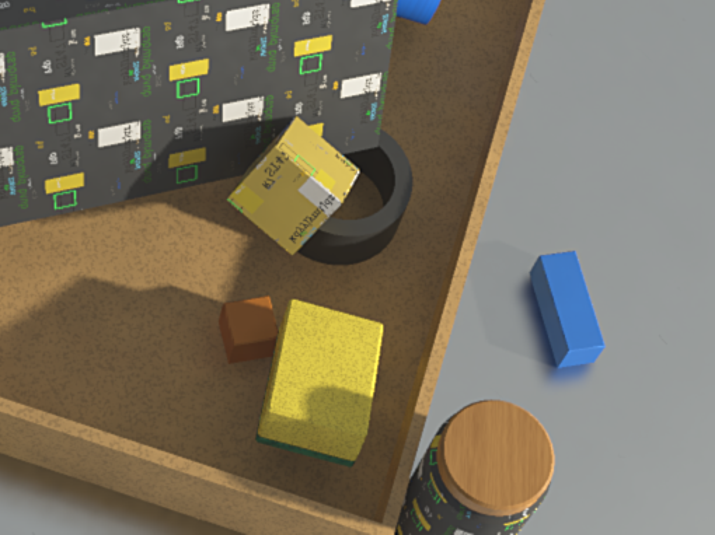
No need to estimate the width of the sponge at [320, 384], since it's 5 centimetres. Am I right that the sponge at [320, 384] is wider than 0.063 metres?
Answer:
No
